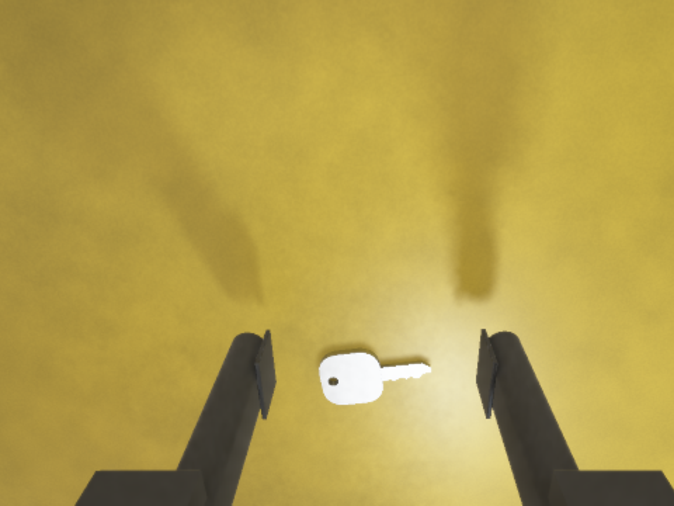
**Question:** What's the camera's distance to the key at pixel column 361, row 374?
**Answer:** about 18 cm

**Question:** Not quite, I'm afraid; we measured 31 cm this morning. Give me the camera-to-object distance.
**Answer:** 31 cm

